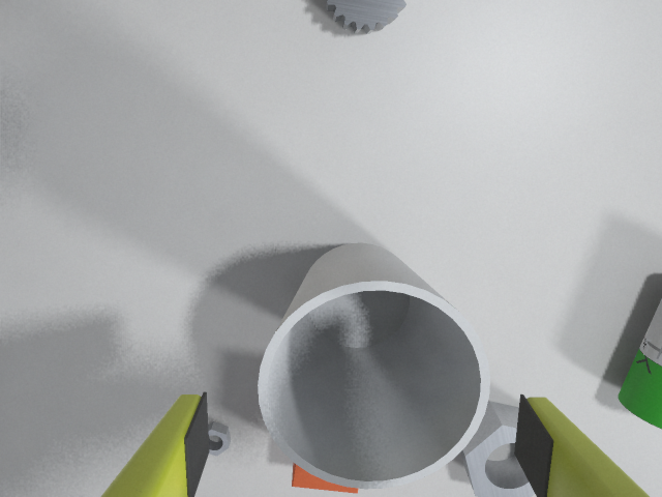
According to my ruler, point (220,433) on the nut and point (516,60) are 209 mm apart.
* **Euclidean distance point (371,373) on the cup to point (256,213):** 84 mm.
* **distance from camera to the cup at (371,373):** 245 mm.
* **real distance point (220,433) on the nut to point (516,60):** 209 mm.
